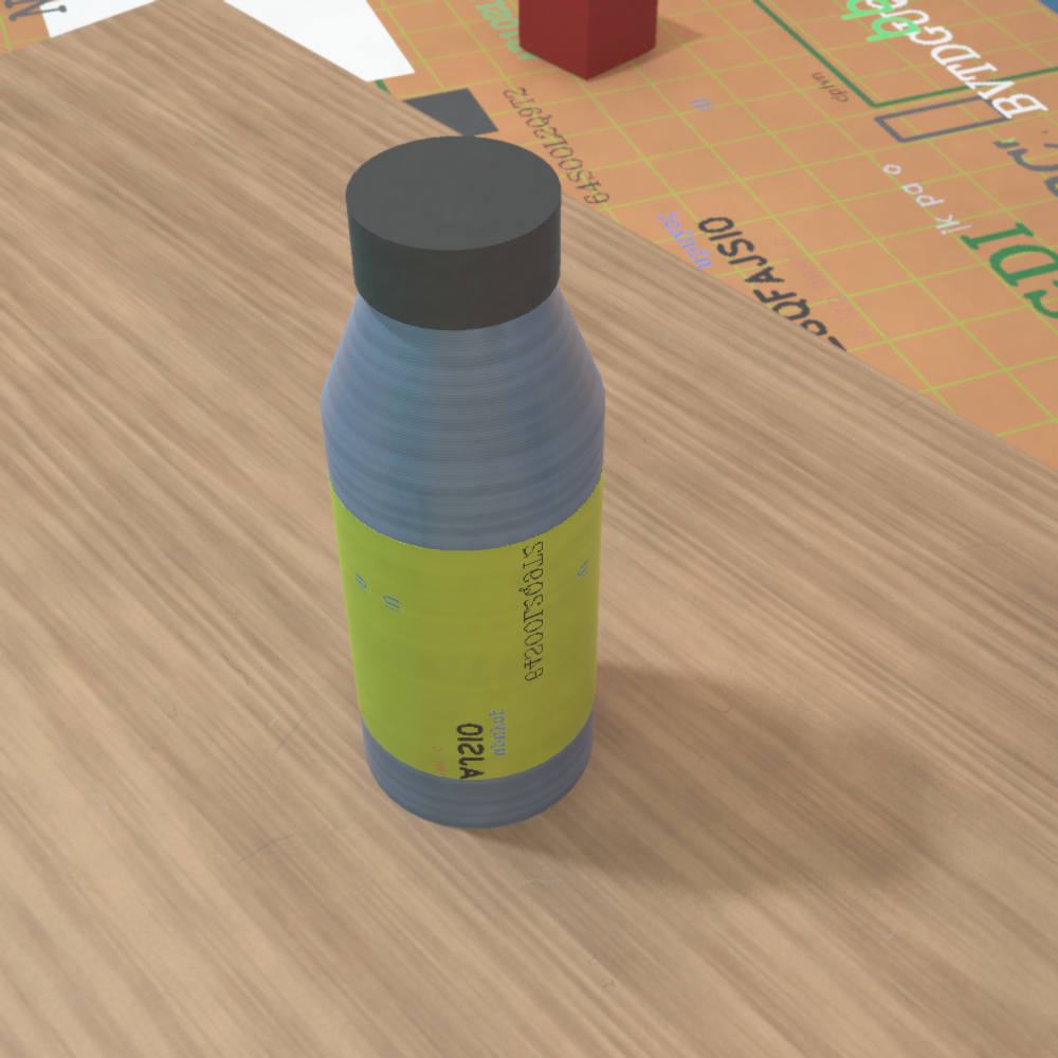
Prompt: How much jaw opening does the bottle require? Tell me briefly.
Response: Looks like 43 millimetres.

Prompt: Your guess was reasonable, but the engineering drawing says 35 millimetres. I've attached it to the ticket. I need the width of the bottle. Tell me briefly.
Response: 35 millimetres

